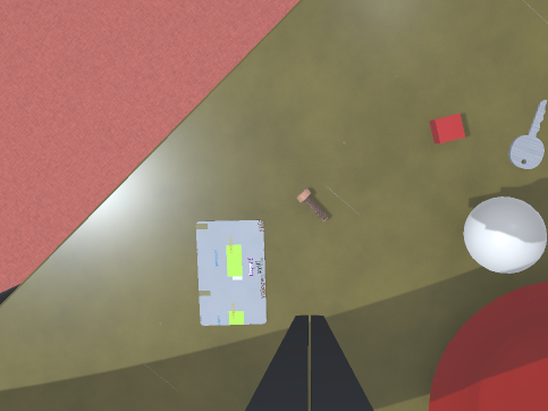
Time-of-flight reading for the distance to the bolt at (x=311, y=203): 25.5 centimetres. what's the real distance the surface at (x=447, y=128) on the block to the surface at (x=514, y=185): ~5.7 centimetres.
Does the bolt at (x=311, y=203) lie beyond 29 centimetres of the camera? No.
